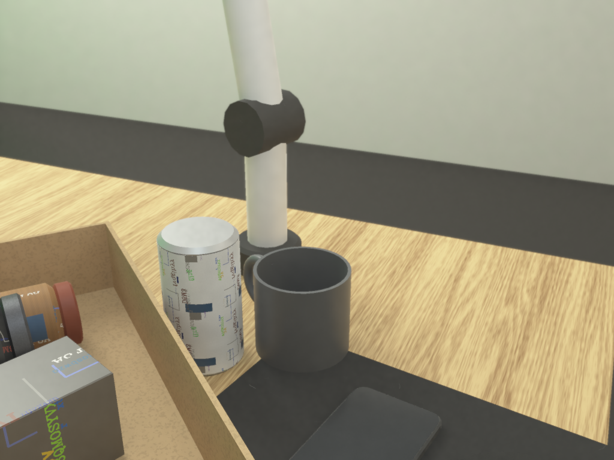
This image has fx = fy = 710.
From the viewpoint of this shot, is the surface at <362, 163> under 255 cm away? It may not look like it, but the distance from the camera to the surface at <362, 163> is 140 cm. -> Yep.
